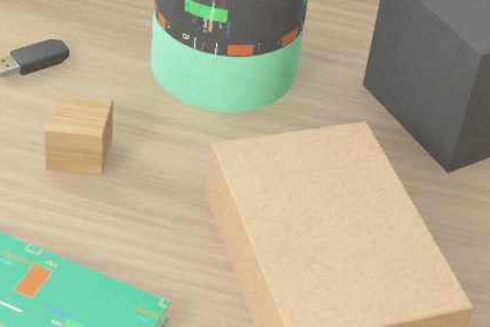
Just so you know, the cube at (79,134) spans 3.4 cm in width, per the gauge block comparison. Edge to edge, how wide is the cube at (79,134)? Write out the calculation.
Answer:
Real span = 3.4 cm, as given
No estimate is needed, so the answer is 3.4 cm.
